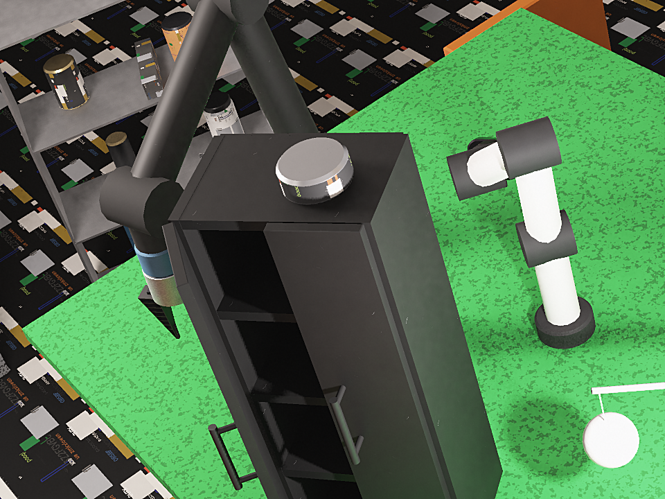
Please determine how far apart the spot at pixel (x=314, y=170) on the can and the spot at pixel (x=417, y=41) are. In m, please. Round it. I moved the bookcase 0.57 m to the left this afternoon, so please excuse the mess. Approx. 2.8 m
